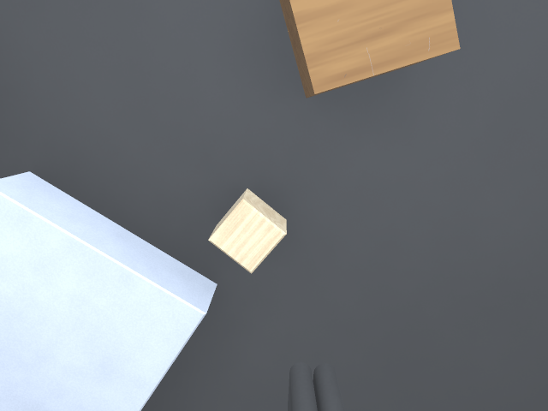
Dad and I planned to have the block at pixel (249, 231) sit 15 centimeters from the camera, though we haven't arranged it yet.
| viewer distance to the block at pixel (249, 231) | 16.7 centimeters |
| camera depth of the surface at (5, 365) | 17.7 centimeters |
